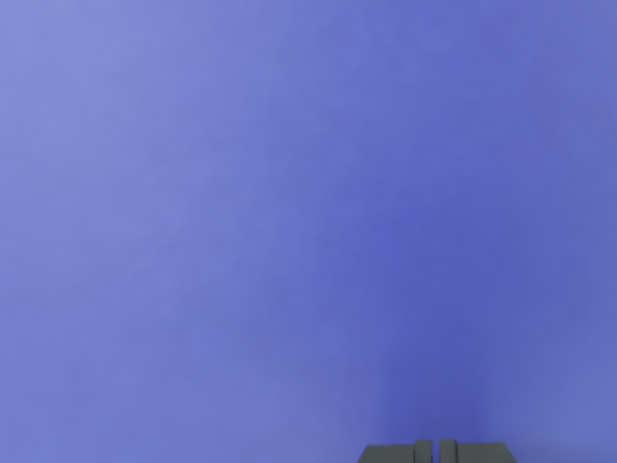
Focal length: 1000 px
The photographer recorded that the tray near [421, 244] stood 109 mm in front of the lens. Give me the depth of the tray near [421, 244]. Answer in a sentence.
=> You said it's 109 mm.
